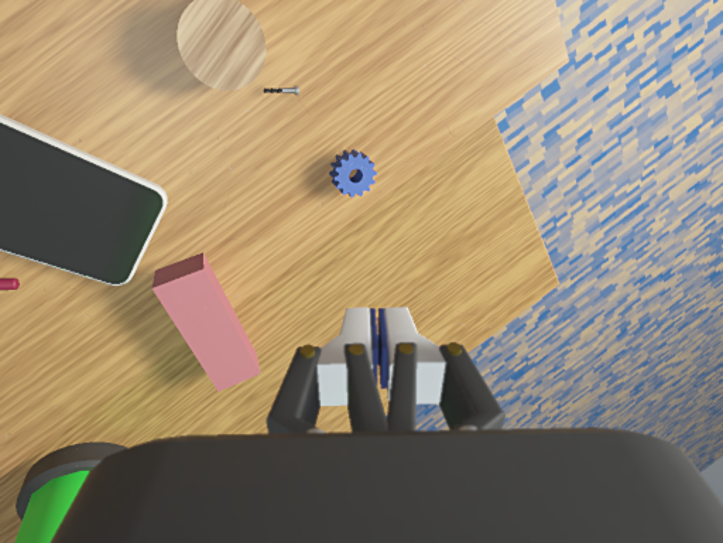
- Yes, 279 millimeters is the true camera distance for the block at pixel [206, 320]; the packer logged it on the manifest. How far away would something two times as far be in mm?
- 558 millimeters
